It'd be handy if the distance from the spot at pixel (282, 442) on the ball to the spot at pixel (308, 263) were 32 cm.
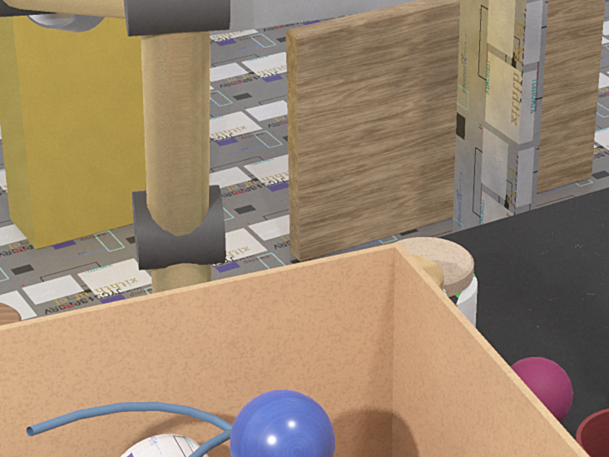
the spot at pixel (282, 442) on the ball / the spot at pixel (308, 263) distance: 15.1 cm.
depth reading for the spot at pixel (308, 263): 117.6 cm.
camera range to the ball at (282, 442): 106.7 cm.
